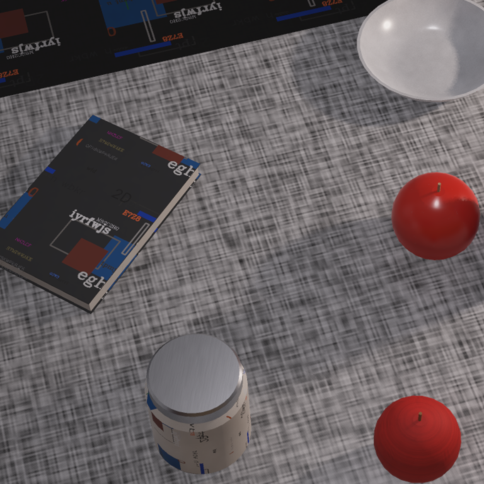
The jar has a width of 7.7 cm.
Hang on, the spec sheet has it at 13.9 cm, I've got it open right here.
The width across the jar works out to 13.9 cm.
